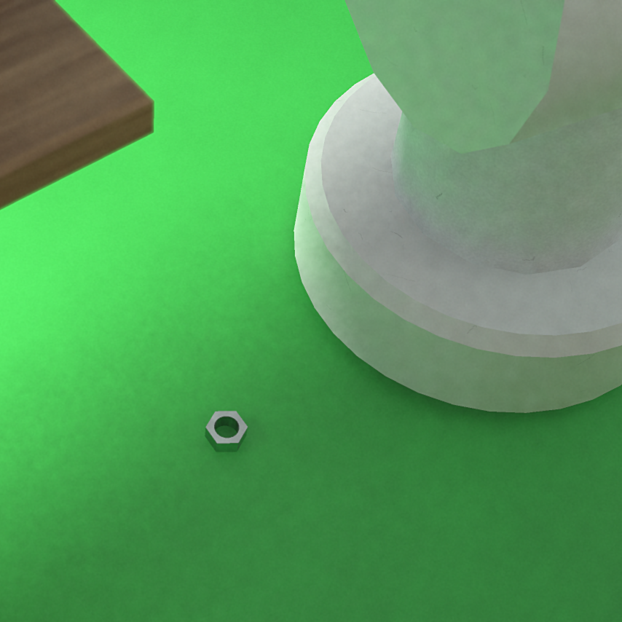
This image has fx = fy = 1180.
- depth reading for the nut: 316 mm.
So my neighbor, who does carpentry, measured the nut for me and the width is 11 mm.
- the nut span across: 11 mm.
